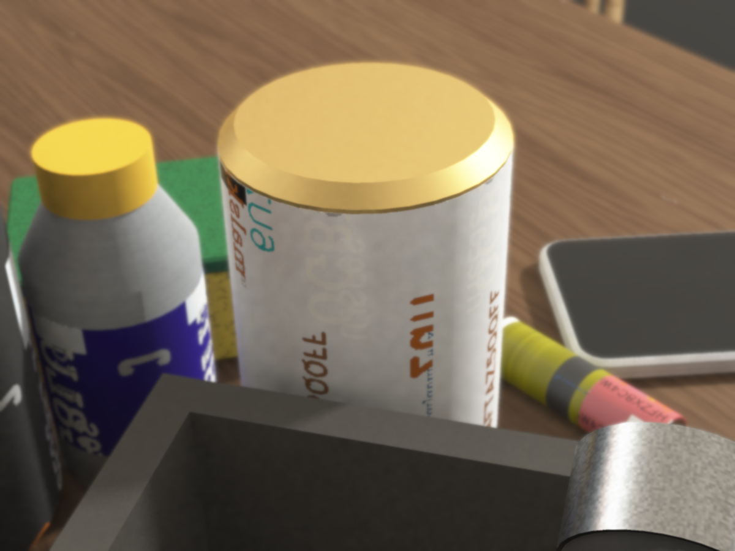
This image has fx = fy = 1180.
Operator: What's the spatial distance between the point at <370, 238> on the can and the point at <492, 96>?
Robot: 31.7 cm
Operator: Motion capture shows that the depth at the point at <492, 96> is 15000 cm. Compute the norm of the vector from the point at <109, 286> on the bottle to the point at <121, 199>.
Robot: 2.2 cm
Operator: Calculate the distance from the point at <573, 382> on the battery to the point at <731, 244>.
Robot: 11.1 cm
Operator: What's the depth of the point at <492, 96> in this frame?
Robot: About 54.4 cm, going by the photo. Is 15000 cm a typo?
